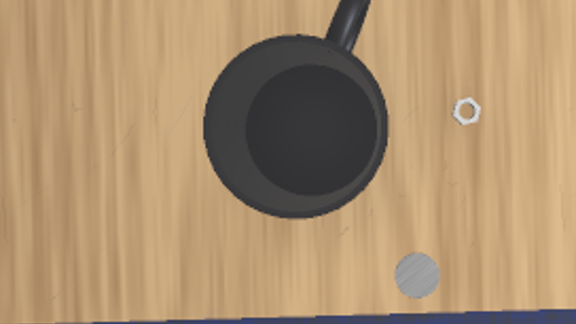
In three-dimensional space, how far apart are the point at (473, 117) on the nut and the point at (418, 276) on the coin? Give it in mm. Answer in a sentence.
A string stretched from the point at (473, 117) on the nut to the point at (418, 276) on the coin would measure 88mm.
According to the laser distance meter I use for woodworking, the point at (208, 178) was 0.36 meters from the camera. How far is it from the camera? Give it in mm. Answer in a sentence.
The range from the camera to the point at (208, 178) is 360mm.
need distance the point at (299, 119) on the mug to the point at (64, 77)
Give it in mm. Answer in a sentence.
In the real scene, the point at (299, 119) on the mug and the point at (64, 77) are separated by 122mm, point to point.
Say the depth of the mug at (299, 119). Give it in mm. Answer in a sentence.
Relative to the camera, the mug at (299, 119) sits at a depth of 350mm.
